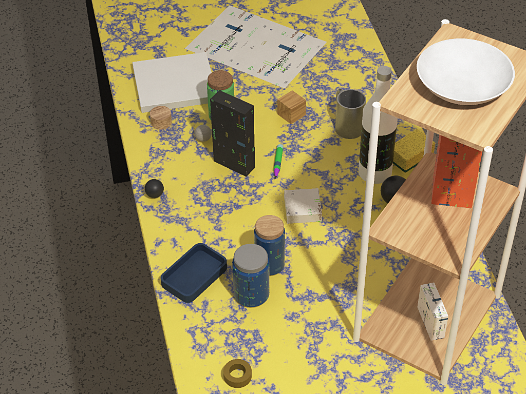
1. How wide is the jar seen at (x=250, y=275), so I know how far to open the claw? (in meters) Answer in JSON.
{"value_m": 0.07}
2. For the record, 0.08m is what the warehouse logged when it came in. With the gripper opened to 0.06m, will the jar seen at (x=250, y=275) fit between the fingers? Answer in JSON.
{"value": false}
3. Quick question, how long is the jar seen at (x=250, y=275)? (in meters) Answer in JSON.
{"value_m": 0.15}
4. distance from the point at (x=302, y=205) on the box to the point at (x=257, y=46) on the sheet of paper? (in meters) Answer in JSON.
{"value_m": 0.66}
